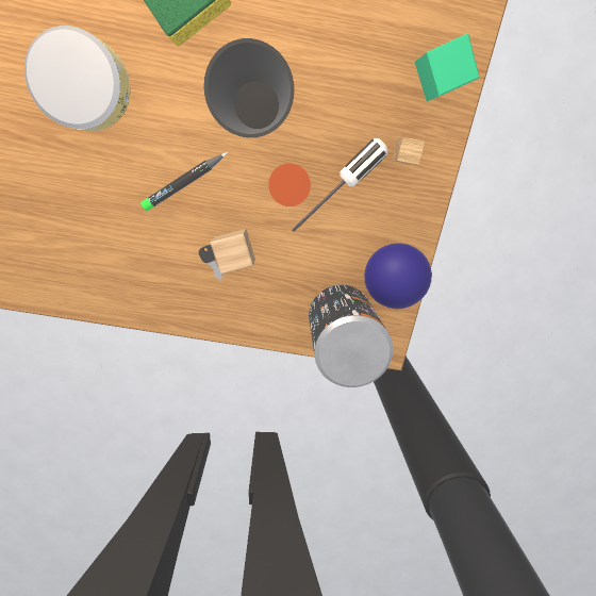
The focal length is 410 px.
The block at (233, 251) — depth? 0.427 m.
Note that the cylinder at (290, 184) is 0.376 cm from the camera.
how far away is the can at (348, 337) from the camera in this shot 0.379 m.
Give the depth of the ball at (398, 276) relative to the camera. 0.406 m.
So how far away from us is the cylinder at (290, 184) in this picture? About 0.376 m, going by the photo. Is 0.376 cm a typo?
